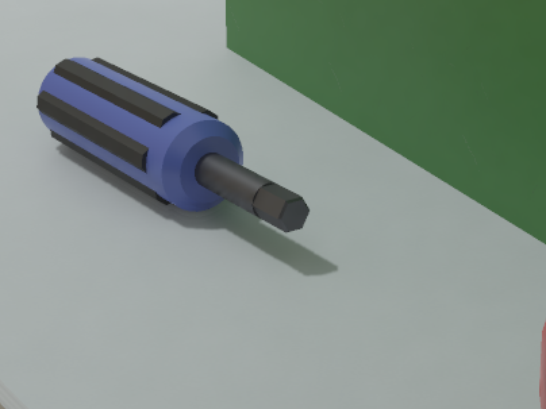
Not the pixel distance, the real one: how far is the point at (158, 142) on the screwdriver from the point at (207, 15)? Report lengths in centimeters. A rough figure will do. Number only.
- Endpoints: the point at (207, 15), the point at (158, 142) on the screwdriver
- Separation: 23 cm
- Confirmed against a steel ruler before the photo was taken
23
